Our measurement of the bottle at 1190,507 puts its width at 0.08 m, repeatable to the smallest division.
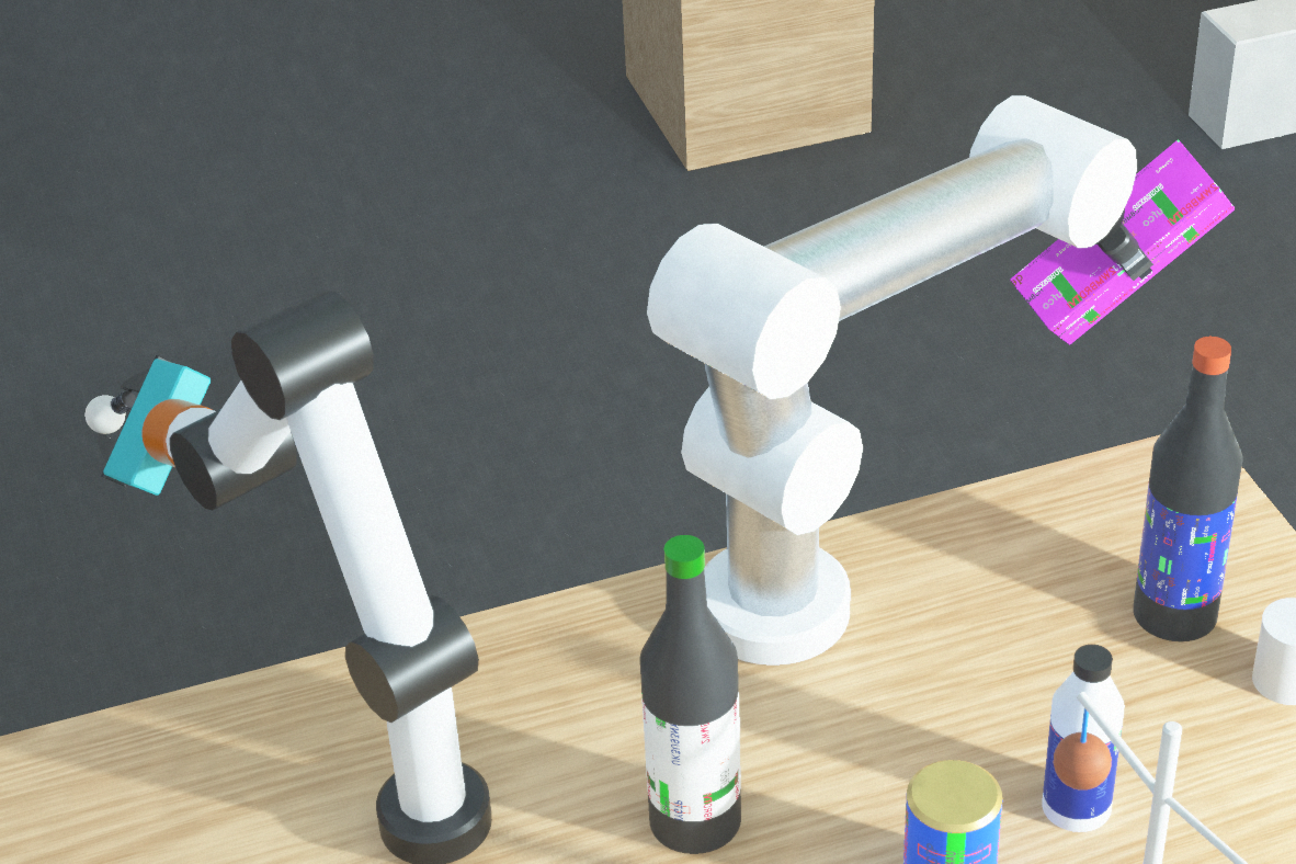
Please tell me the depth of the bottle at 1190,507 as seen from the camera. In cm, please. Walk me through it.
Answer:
Actual span ~ 8.0 cm, as given
Edges: (1150, 482), (1235, 495)
Span in the image = sqrt((1235 - 1150)**2 + (495 - 482)**2) = 86 px
Focal length ~ 2350 px
Distance = focal length * actual span / span in the image = 2350 * 8.0 / 86 = 218.6 cm
